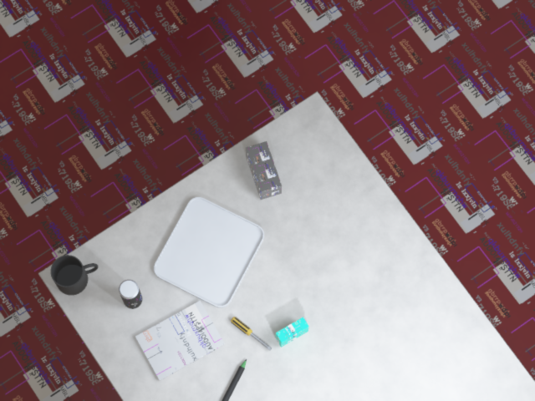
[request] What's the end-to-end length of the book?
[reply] 20 cm
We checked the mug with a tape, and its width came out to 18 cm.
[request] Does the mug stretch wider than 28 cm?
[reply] No
